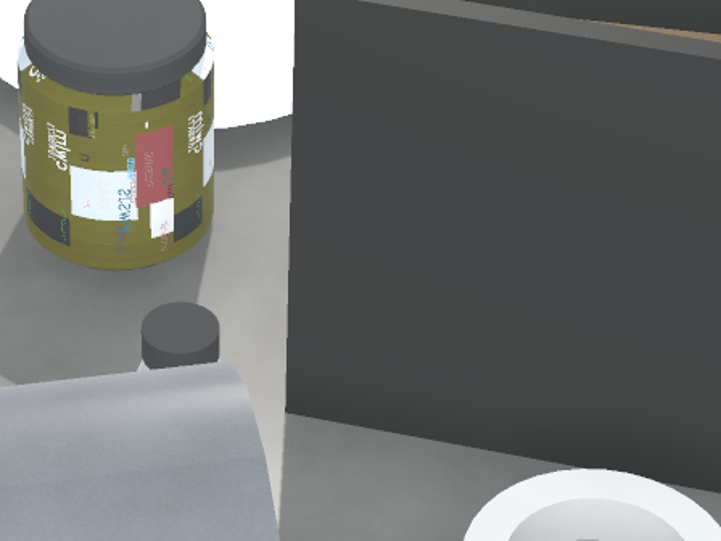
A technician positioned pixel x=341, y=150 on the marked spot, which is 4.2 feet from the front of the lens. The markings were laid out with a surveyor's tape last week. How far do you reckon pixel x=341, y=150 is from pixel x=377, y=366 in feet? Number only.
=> 0.4
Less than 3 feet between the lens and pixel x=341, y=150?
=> Nope
